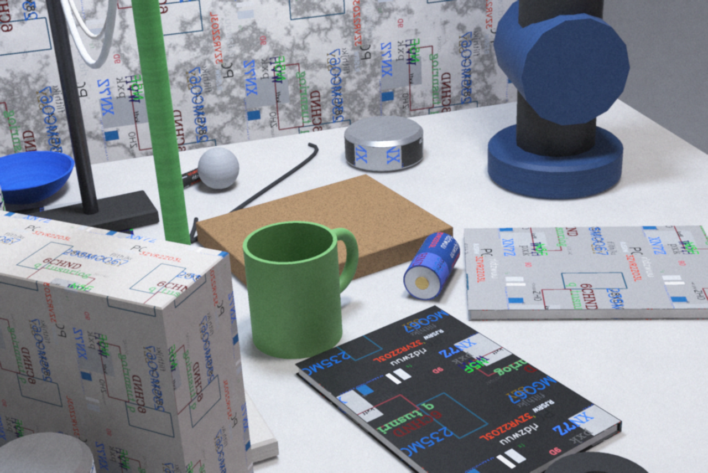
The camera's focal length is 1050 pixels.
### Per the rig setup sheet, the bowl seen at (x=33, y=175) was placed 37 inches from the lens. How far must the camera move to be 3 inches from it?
34 inches

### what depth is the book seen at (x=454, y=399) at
~23.9 inches

